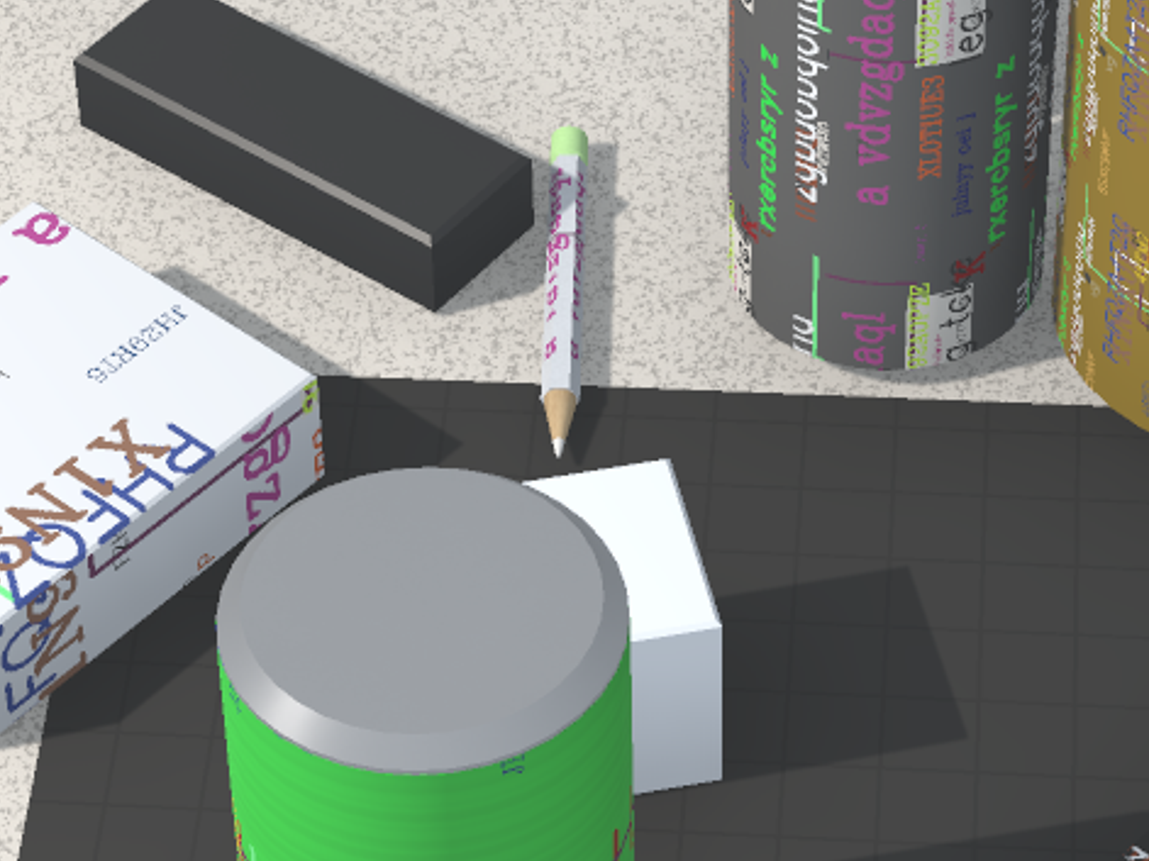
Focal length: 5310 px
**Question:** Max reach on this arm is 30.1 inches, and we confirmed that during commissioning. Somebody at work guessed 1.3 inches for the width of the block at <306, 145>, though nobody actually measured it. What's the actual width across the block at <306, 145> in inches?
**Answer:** ~1.4 inches

